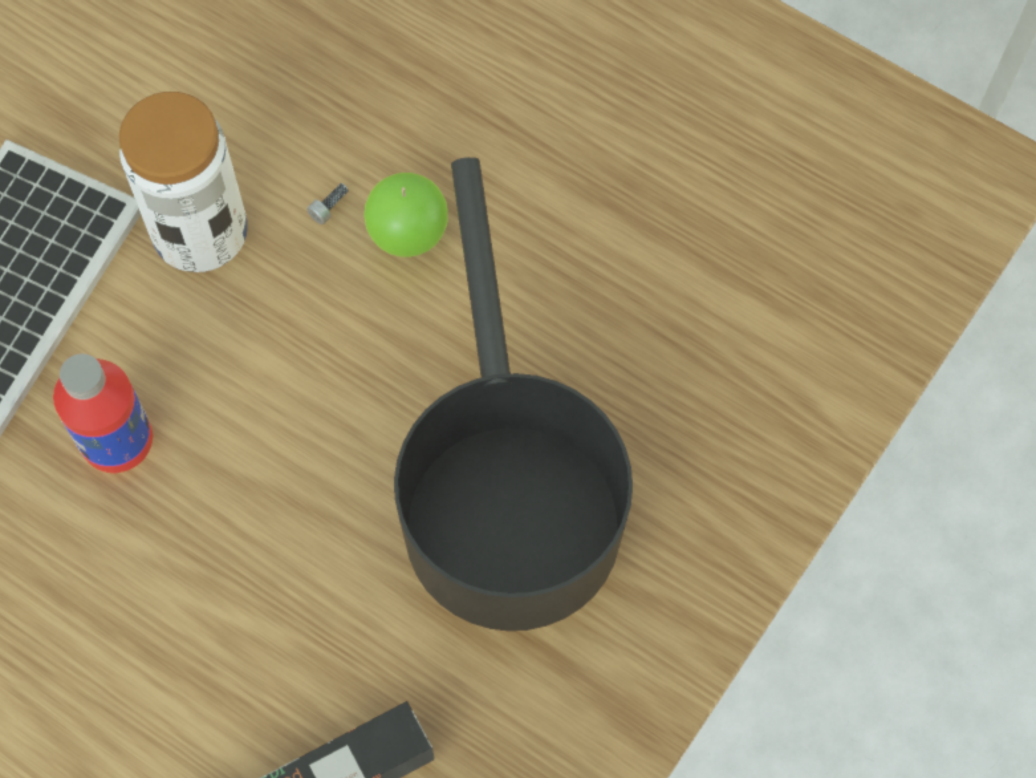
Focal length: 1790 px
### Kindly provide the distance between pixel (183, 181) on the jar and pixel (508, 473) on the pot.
0.33 m

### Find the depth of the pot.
1.37 m

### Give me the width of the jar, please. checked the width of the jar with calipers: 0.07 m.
0.07 m

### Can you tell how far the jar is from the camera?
1.23 m

